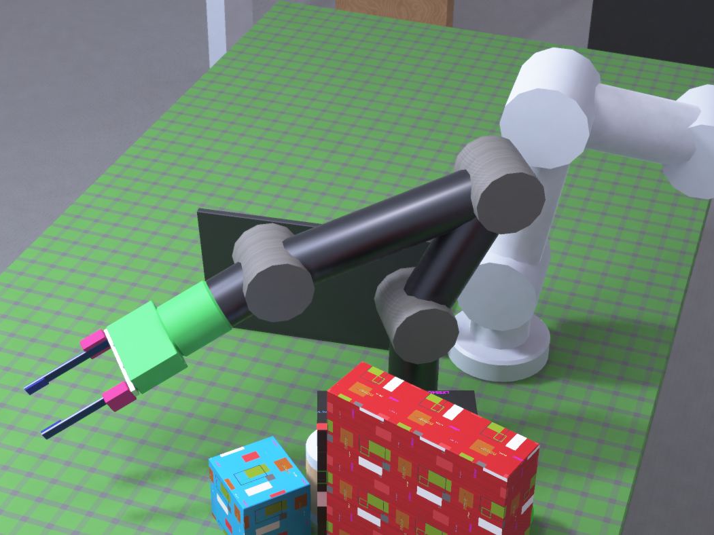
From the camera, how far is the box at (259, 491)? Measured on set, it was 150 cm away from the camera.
150 cm

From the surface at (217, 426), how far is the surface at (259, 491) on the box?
around 24 cm

